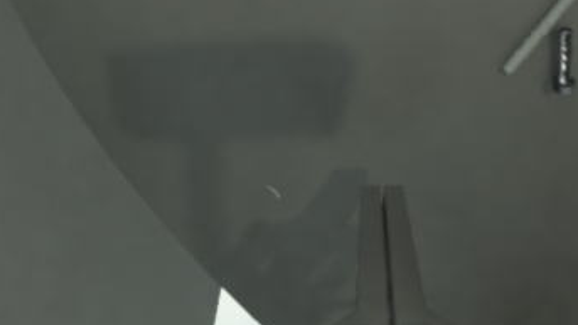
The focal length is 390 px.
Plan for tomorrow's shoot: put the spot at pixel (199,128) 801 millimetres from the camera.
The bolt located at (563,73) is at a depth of 93 millimetres.
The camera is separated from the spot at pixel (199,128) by 129 millimetres.
